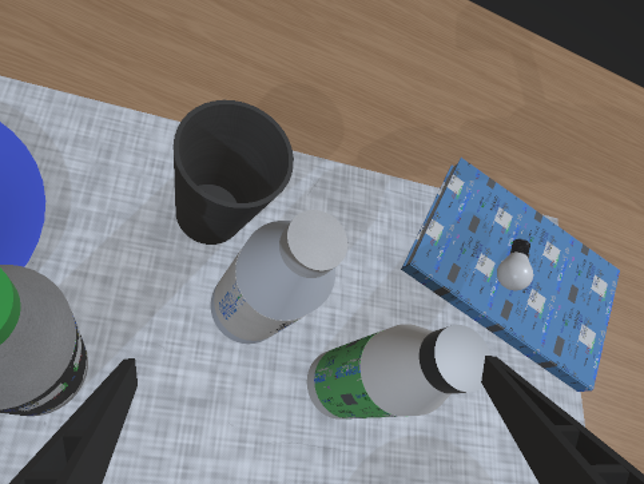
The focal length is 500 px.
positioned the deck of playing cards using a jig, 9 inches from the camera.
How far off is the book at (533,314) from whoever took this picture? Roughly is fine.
Roughly 17 inches

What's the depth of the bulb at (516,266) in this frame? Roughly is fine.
Roughly 16 inches

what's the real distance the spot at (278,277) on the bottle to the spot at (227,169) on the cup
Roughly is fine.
Roughly 5 inches

